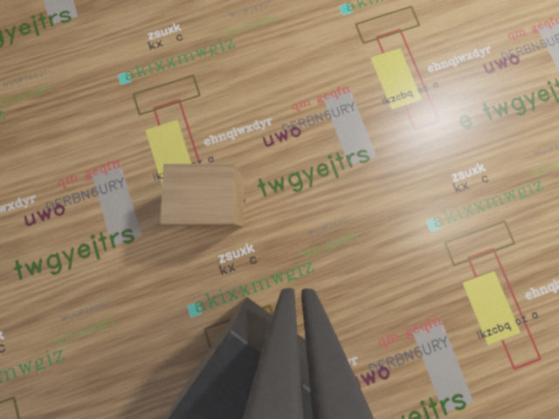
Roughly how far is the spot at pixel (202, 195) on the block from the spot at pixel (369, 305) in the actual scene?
about 0.133 m
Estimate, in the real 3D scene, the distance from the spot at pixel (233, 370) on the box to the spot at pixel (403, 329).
about 0.123 m
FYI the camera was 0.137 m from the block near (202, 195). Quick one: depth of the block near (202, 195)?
0.137 m
